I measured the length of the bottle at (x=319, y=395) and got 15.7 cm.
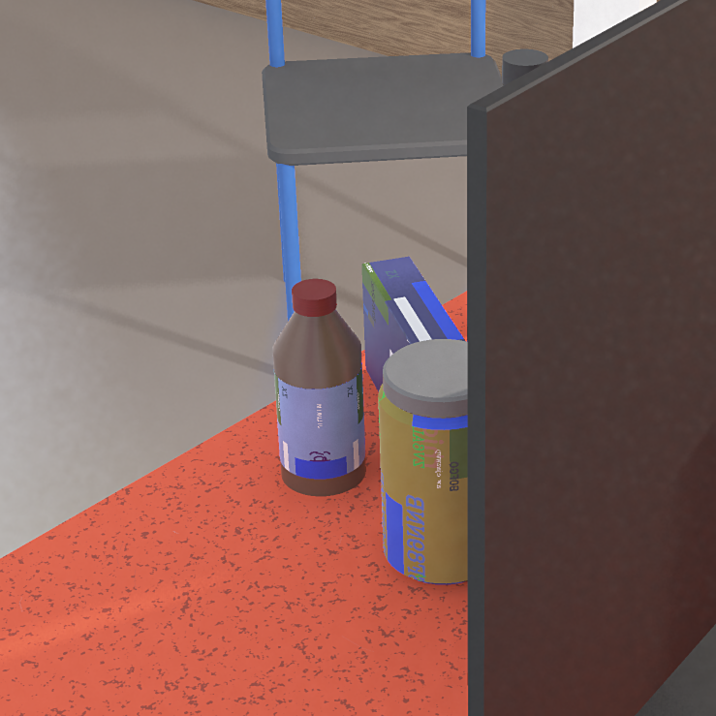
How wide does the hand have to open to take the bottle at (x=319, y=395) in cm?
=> 6 cm
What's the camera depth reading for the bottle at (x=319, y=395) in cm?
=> 113.6 cm
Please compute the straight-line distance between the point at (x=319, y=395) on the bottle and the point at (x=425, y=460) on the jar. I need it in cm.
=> 12.9 cm
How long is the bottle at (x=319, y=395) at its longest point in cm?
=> 15.7 cm
